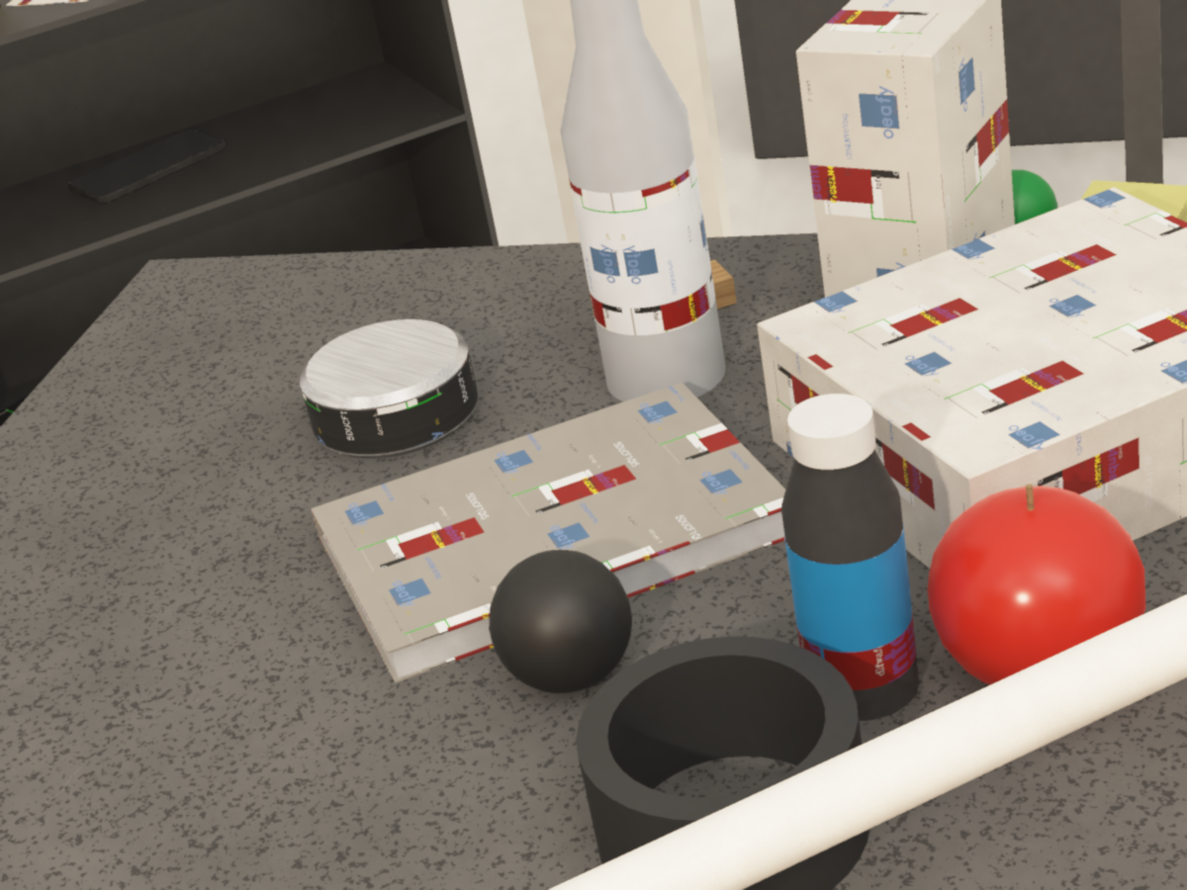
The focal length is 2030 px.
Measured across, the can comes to 83mm.
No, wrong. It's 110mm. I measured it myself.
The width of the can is 110mm.
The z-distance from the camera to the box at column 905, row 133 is 1234mm.
